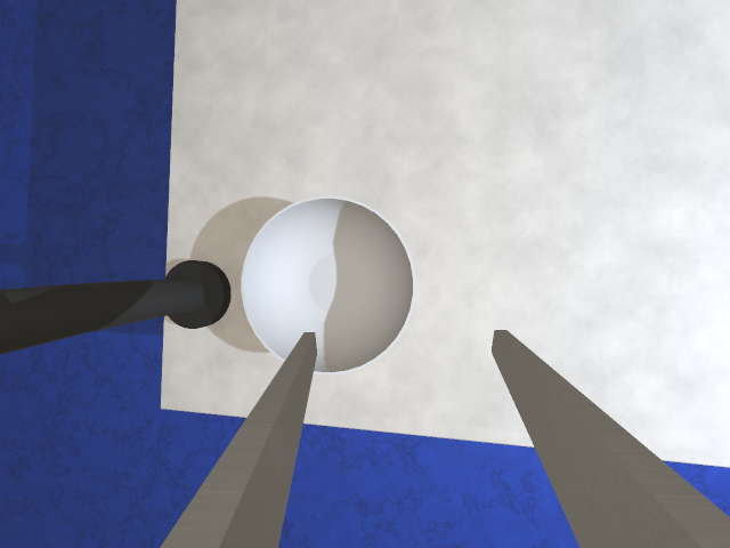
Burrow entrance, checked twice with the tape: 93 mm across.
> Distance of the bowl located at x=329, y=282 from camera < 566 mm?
Yes.
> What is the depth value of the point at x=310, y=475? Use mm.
1149
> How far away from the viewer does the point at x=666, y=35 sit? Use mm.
350
